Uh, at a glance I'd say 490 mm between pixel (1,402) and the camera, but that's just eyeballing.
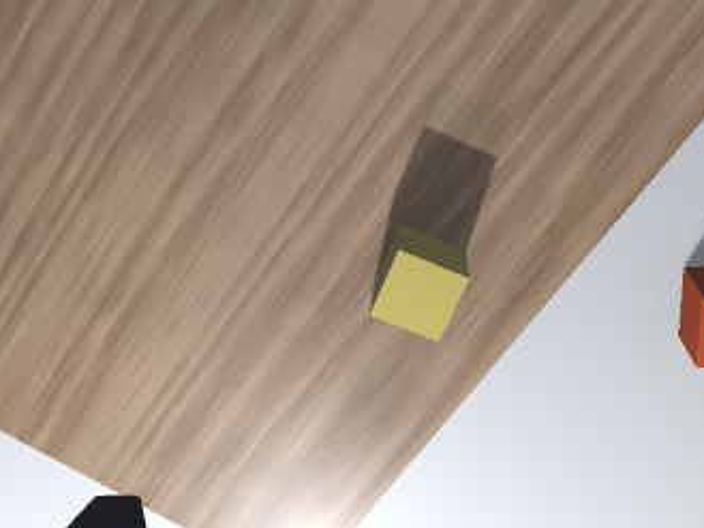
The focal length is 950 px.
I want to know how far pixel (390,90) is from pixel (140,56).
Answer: Around 80 mm.
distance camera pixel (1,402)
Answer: Around 373 mm.
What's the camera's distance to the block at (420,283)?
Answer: Around 316 mm.
